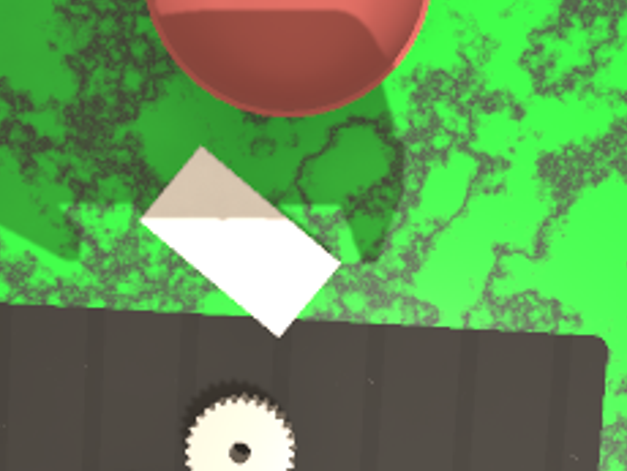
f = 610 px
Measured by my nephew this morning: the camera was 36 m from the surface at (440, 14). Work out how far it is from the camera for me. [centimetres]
That 36 m doesn't fit this picture. I'd estimate 36.3 centimeters.
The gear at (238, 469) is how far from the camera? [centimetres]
approx. 30.2 centimeters
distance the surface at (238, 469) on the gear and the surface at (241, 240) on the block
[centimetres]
approx. 11.9 centimeters
